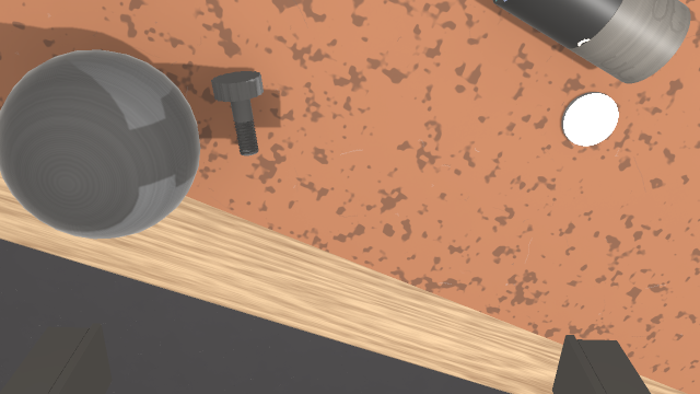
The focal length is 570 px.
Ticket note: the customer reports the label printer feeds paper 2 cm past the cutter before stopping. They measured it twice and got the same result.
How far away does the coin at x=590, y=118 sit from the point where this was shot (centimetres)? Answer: Roughly 24.2 cm
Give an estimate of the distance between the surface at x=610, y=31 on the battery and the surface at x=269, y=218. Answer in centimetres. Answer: Roughly 15.5 cm
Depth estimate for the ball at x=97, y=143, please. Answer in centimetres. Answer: Roughly 17.4 cm
